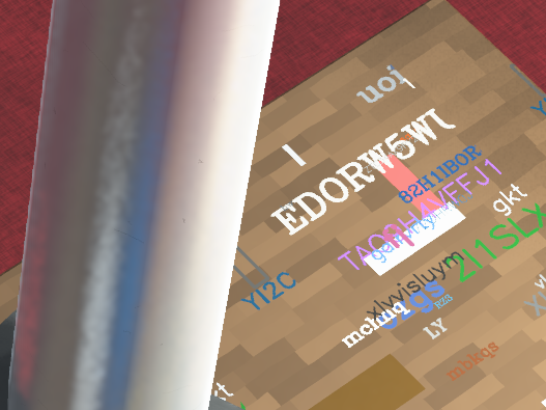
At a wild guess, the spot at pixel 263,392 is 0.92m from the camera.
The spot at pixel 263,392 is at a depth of 1.85m.
